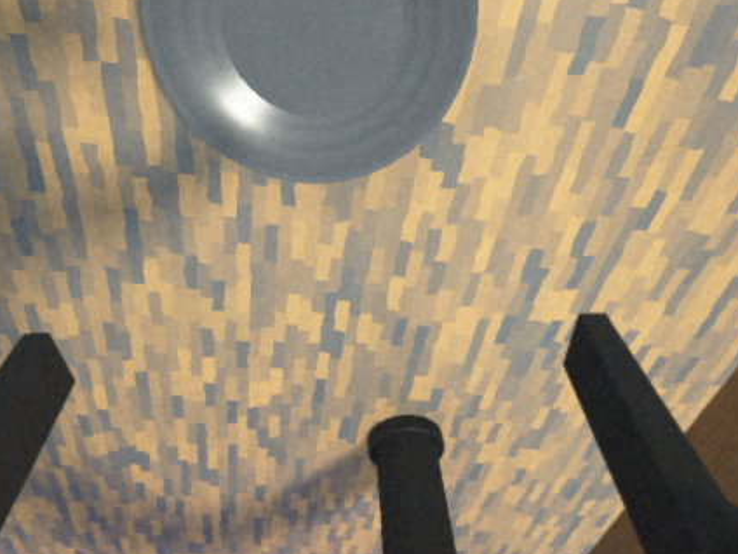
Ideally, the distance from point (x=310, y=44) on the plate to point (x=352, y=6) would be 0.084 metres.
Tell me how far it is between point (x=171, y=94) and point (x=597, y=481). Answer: approx. 0.688 metres
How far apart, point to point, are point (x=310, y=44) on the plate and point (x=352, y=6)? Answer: approx. 0.037 metres
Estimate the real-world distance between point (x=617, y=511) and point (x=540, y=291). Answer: approx. 0.442 metres
